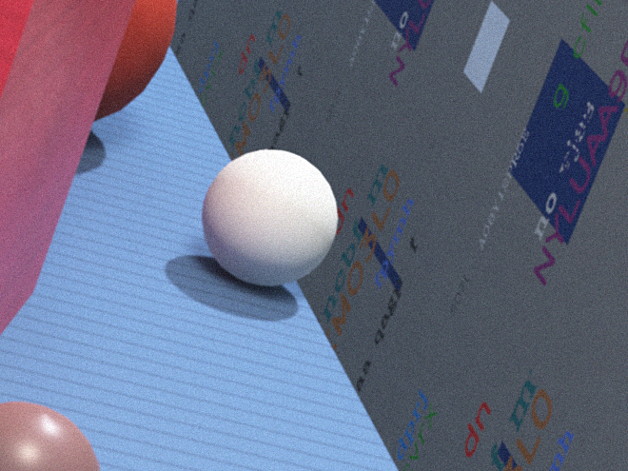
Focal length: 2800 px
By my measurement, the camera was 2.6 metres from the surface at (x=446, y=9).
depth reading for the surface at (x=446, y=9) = 2.6 metres
